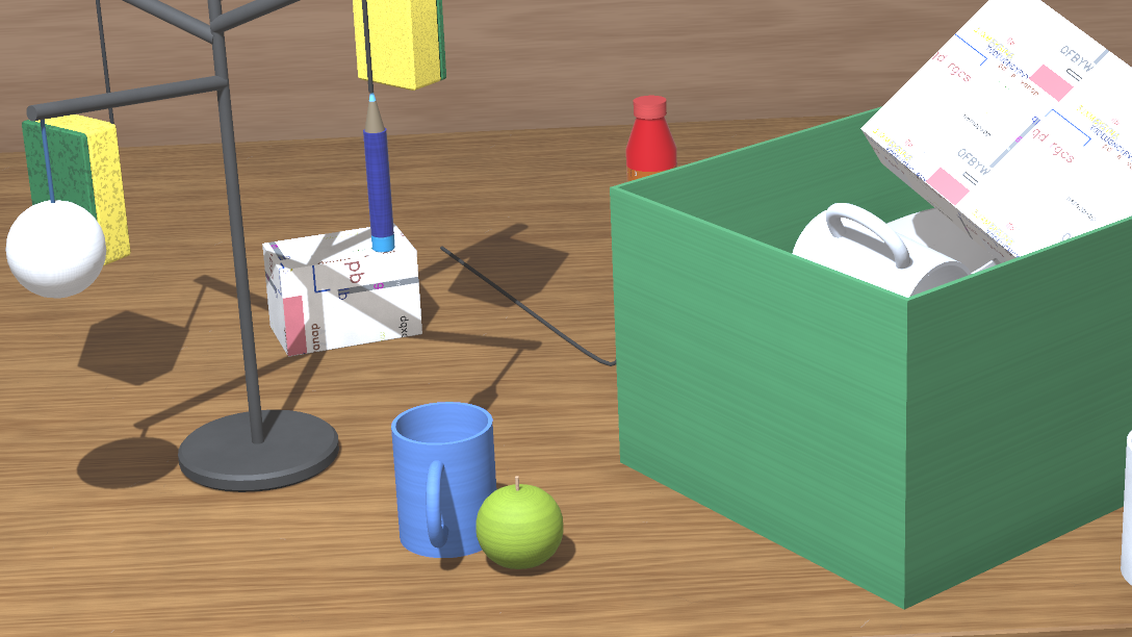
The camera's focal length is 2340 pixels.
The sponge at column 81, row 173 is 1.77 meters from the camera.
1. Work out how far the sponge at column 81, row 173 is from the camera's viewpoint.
1.77 meters
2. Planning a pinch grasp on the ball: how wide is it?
0.07 meters
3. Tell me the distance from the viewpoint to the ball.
1.56 meters
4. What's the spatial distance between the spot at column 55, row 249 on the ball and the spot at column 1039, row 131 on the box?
0.69 meters
